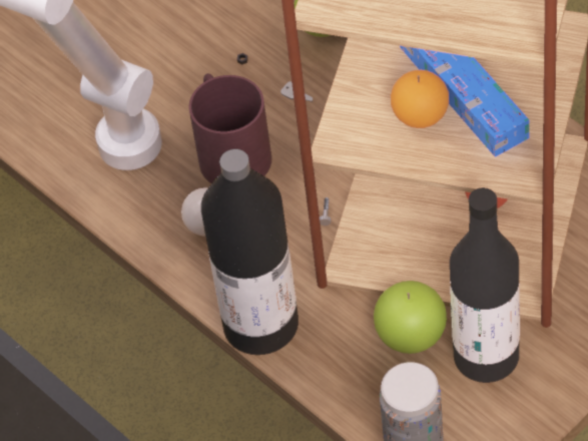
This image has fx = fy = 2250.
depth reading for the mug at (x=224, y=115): 2.75 metres
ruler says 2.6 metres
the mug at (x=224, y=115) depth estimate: 2.6 metres
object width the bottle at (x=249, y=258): 0.08 metres
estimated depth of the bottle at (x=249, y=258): 2.3 metres
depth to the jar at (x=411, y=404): 2.23 metres
